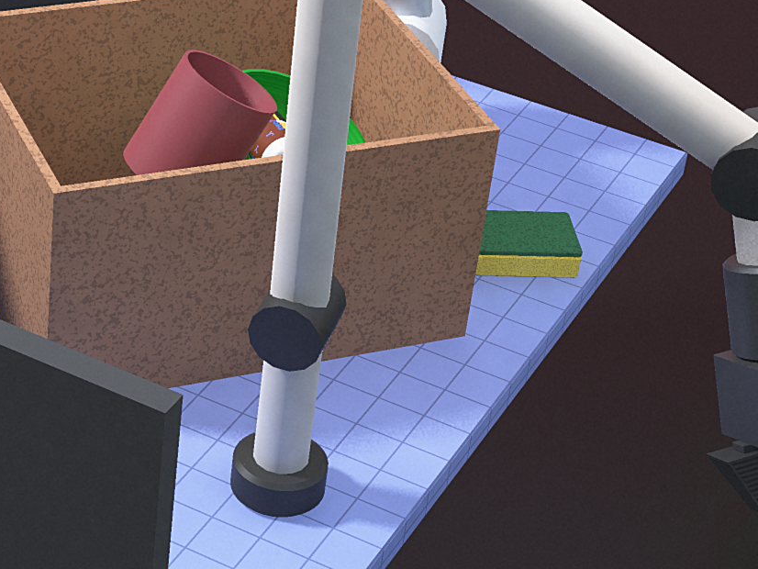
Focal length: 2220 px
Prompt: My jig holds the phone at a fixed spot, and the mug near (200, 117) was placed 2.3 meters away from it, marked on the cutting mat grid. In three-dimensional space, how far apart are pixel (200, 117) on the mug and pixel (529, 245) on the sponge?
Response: 0.52 meters

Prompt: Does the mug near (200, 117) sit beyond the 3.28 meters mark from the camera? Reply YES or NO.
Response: NO

